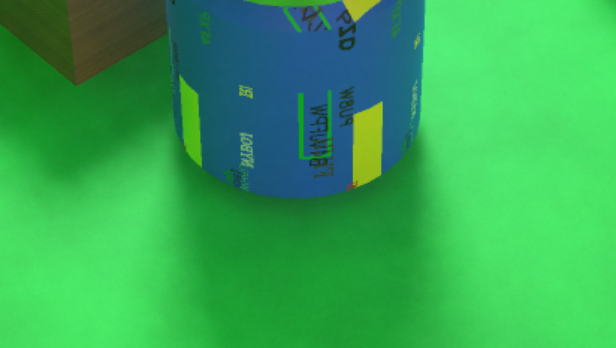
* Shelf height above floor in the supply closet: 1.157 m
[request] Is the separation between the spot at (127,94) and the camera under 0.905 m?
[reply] Yes
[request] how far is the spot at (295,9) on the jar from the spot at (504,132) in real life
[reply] I get 0.11 m.
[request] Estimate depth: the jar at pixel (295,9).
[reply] Roughly 0.615 m.
